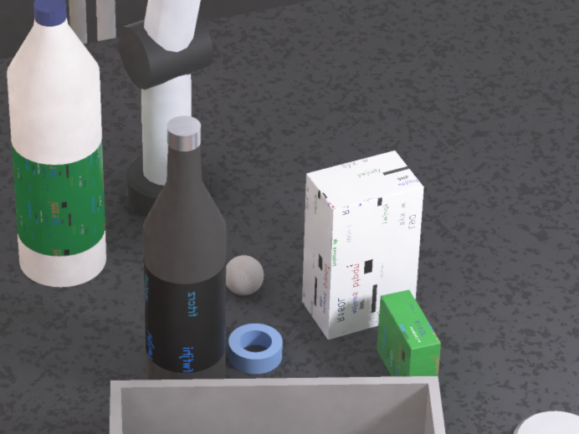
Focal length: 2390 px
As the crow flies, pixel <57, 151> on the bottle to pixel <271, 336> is 1 ft.
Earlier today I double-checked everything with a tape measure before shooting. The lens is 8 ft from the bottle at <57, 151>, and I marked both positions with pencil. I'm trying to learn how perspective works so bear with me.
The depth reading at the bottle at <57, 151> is 8 ft.
